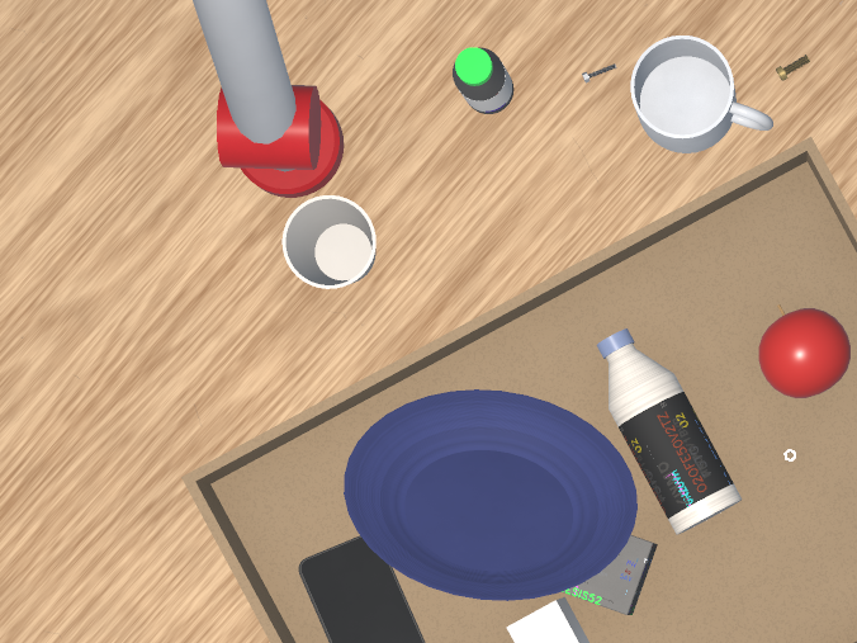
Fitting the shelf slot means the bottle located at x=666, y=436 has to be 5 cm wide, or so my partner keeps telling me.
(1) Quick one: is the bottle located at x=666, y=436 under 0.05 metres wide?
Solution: No
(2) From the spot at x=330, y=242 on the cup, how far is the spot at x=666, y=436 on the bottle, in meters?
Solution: 0.34 metres
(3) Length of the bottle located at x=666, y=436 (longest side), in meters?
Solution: 0.18 metres
